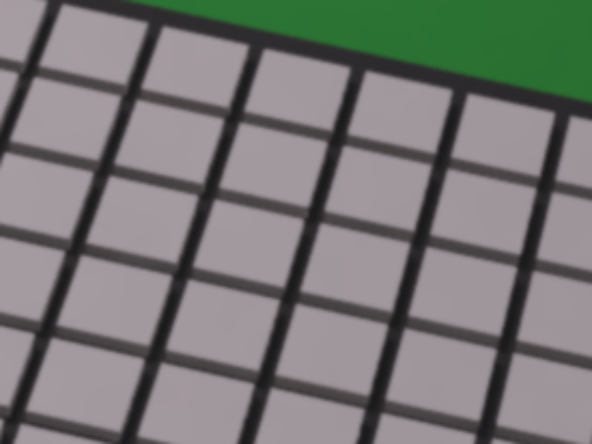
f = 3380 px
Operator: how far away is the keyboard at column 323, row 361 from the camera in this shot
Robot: approx. 22.4 inches
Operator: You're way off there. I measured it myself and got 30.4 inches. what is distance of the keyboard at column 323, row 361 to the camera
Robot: 30.4 inches
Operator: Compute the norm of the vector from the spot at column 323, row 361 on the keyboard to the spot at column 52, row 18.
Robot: approx. 5 inches
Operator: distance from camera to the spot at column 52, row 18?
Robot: approx. 33.2 inches
